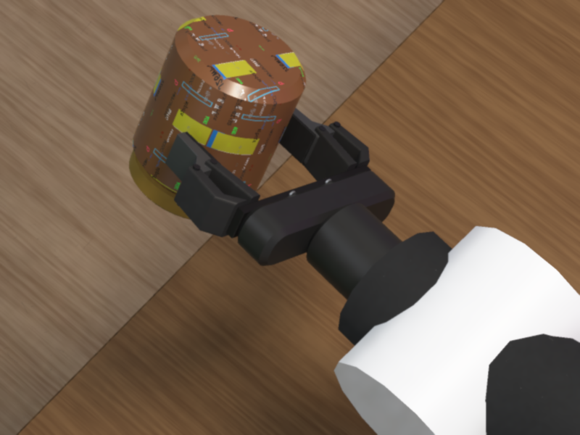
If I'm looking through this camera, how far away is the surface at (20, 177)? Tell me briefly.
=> Close to 2360 millimeters.
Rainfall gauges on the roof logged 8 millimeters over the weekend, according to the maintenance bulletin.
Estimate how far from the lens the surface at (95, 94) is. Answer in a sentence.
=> That's 2401 millimeters.
